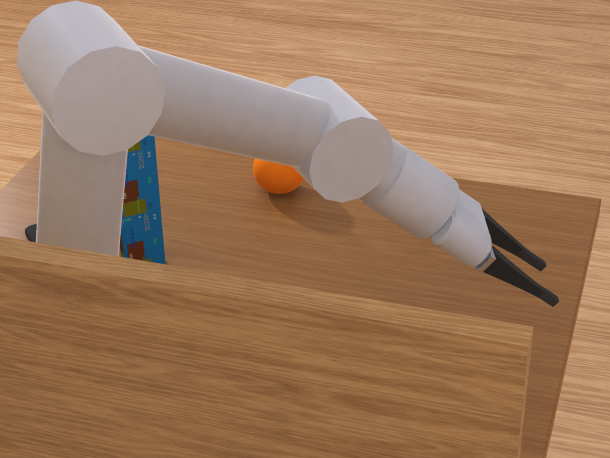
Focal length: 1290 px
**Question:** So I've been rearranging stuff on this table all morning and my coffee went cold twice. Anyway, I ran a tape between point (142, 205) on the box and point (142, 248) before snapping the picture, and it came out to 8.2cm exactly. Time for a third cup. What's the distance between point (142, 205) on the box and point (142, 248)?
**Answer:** 8.2cm

